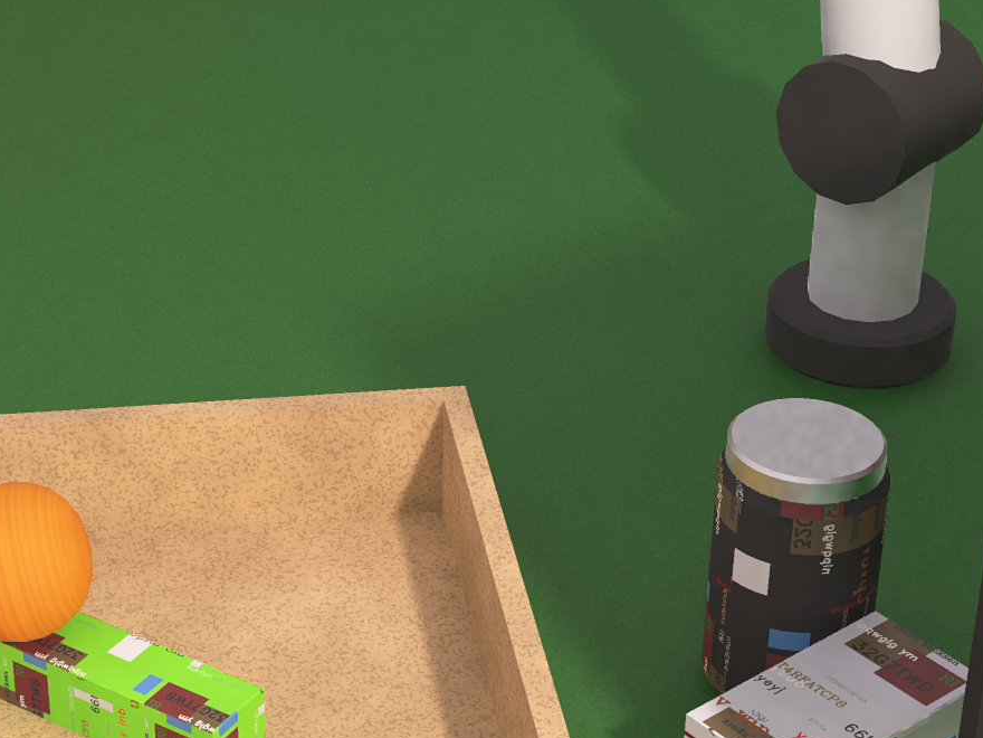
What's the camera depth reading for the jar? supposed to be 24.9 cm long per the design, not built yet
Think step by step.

Real span ≈ 12.5 cm
Opposite edges: (788, 656), (810, 399)
Span in pixels = √((810 - 788)² + (656 - 399)²) = 258 px
Focal length ≈ 2510 px
Distance from the camera = focal length × real span / span in pixels = 2510 × 12.5 / 258 = 121.6 cm
